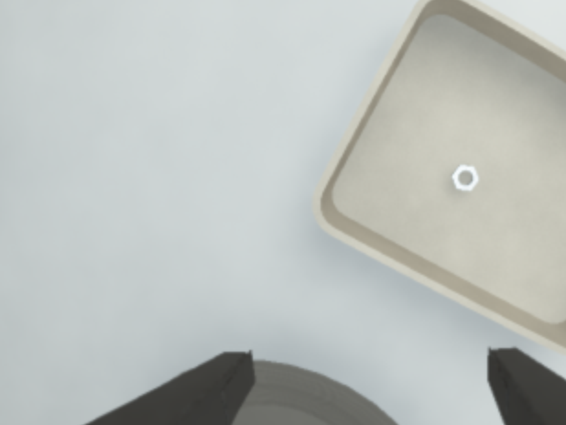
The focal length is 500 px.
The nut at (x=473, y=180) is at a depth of 7.6 inches.
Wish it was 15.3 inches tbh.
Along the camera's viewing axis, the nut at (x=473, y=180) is 7.6 inches out.
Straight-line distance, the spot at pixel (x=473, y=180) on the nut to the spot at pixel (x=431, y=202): 0.8 inches.
